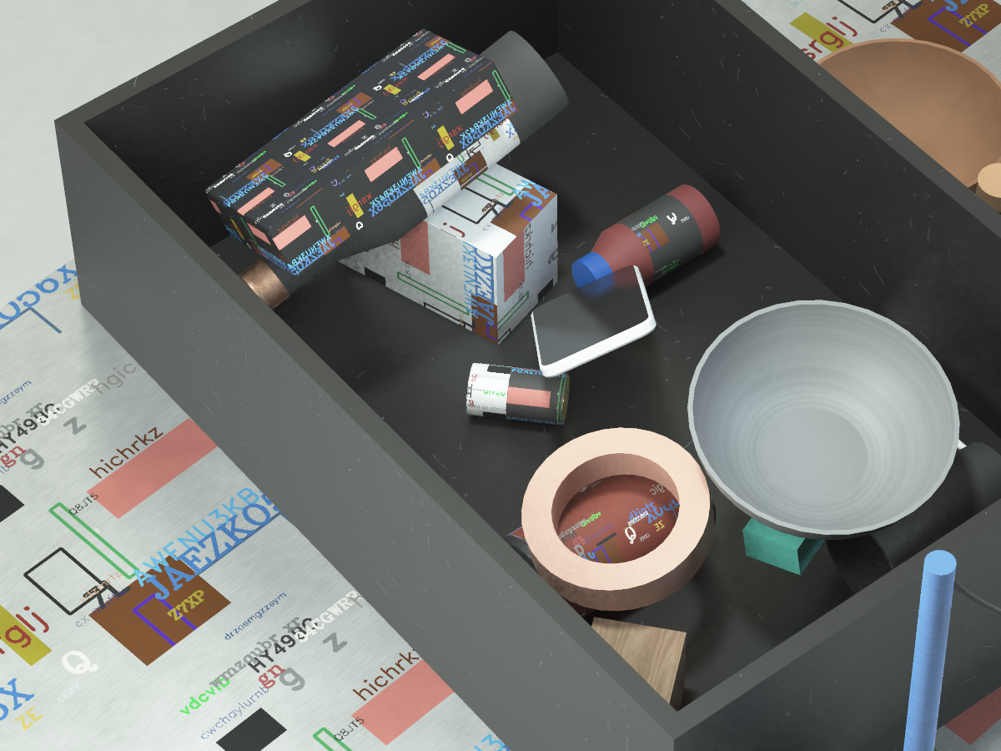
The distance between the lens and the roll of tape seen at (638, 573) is 2.19 m.
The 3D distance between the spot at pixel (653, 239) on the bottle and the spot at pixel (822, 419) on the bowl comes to 0.23 m.
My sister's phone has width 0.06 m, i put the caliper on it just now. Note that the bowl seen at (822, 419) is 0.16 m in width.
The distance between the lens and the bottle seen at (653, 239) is 2.46 m.
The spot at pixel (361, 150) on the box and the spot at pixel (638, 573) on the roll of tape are 0.32 m apart.
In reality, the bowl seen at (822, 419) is 0.16 m wide.
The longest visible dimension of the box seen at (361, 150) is 0.19 m.
